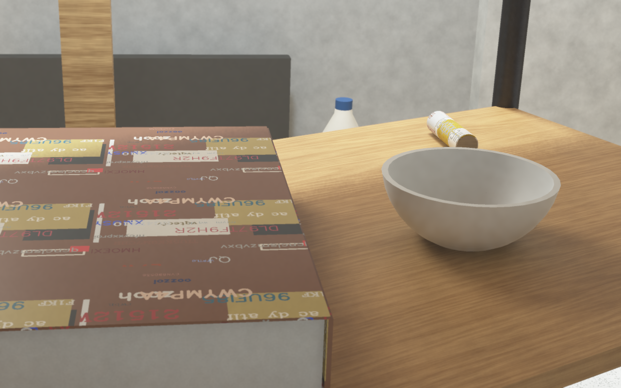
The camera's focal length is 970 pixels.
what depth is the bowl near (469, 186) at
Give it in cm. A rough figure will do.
49

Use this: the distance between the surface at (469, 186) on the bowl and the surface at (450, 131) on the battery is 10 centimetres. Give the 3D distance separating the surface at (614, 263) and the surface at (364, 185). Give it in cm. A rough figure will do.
14

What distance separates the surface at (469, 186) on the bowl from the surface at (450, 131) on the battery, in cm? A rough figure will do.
10

